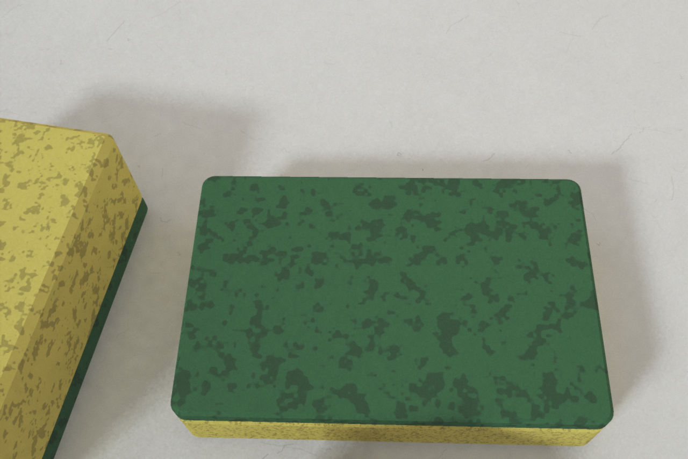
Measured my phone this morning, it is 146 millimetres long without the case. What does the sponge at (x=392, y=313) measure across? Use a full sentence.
Measured across, the sponge at (x=392, y=313) comes to 73 millimetres.

